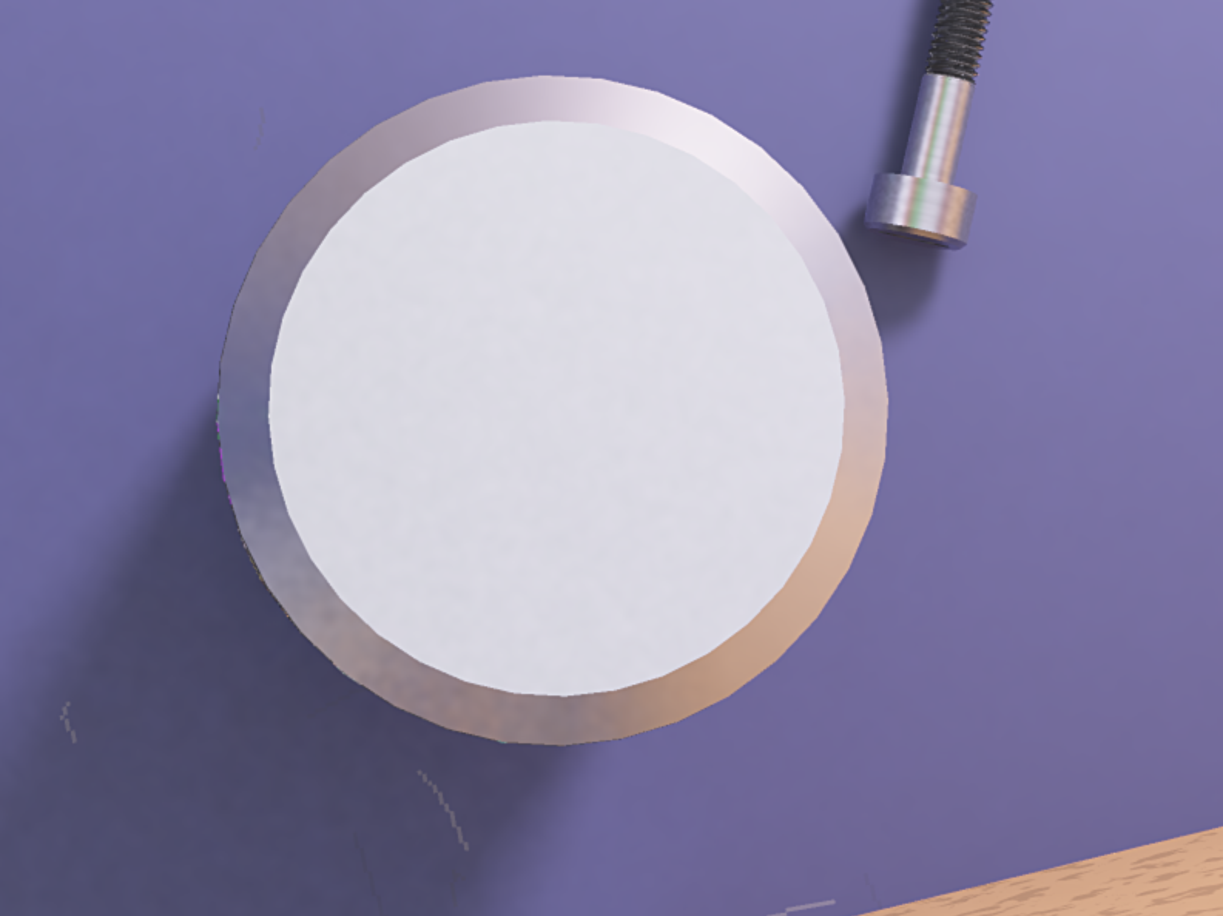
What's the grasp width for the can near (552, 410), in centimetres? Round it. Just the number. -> 5
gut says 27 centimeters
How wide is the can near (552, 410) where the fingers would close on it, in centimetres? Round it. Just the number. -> 5
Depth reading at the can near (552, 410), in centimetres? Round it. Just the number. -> 33
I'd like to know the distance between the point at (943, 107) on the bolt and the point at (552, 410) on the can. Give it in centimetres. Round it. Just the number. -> 14
